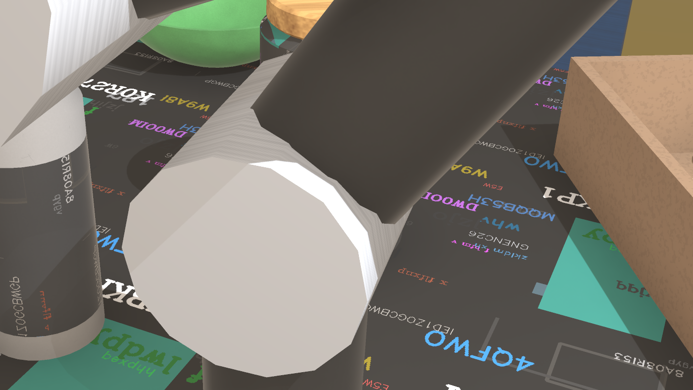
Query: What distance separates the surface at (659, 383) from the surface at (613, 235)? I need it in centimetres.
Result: 13.1 centimeters.
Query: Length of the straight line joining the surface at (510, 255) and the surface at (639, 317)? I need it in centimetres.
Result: 8.5 centimeters.
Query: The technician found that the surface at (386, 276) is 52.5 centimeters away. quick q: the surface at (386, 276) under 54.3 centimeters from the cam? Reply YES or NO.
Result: YES.
